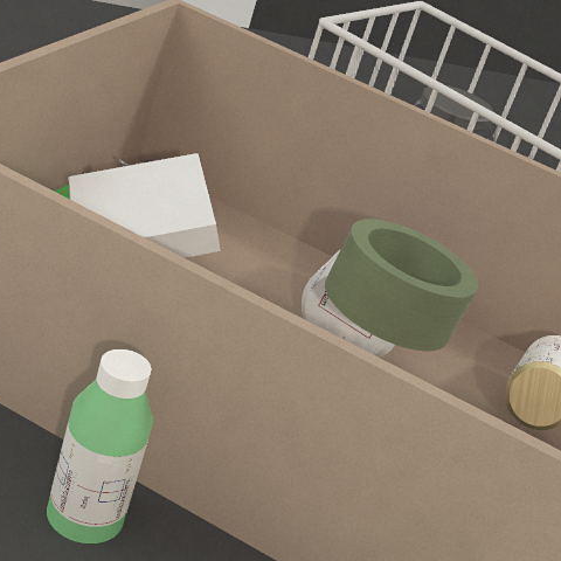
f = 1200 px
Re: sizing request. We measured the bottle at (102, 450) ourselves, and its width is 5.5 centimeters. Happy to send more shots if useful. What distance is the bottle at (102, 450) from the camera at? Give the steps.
Physical size ≈ 5.5 cm (as stated)
Edge pixels: (64, 435), (142, 456)
Size in pixels = sqrt((142 - 64)^2 + (456 - 435)^2) = 81 px
Distance = focal length * physical size / size in pixels = 1200 * 5.5 / 81 = 81.5 cm
